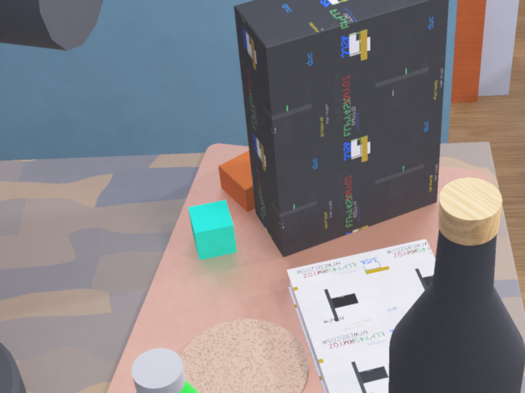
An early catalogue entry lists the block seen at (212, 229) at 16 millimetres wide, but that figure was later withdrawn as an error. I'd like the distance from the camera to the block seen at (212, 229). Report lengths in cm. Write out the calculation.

Real size ≈ 3.4 cm
Edges: (192, 234), (233, 225)
Apparent size = sqrt((233 - 192)^2 + (234 - 225)^2) = 42 px
Focal length ≈ 1080 px
Depth = focal length * real size / apparent size = 1080 * 3.4 / 42 = 87.4 cm
